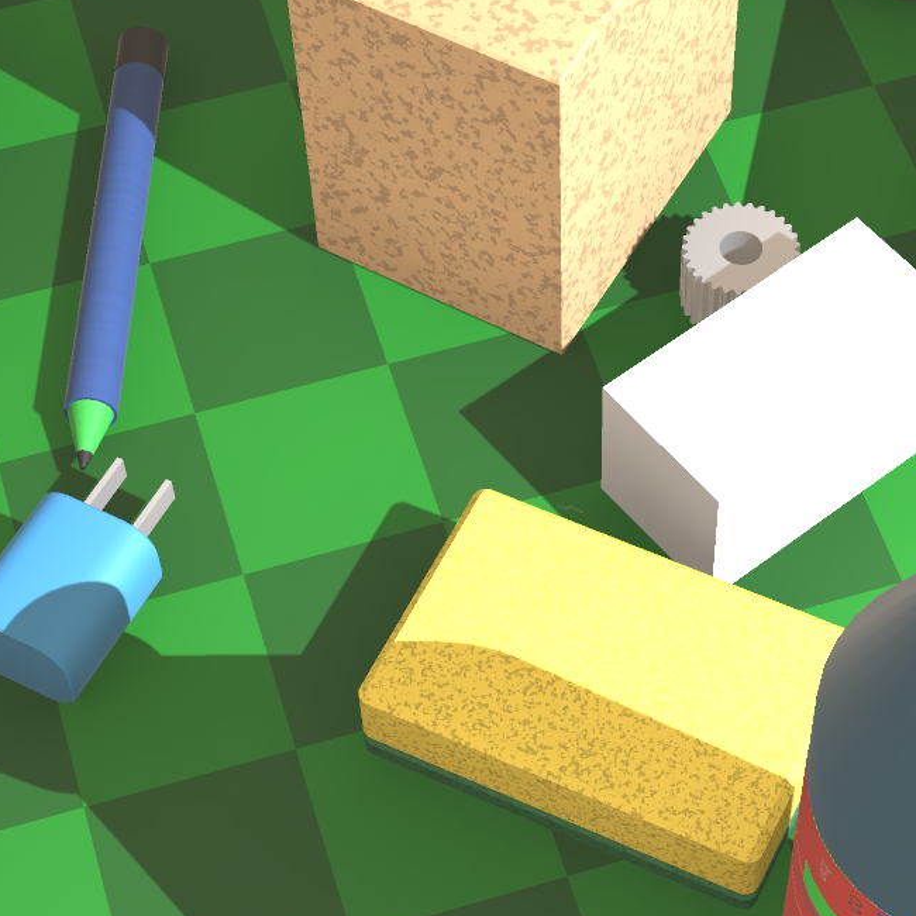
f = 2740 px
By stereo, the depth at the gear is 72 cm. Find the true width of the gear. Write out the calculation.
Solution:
Distance ≈ 72.0 cm (as stated)
Edge pixels: (681, 281), (776, 217)
Apparent size = √((776 − 681)² + (281 − 217)²) = 115 px
Physical size = distance × apparent size / focal length = 72.0 × 115 / 2740 = 3.0 cm
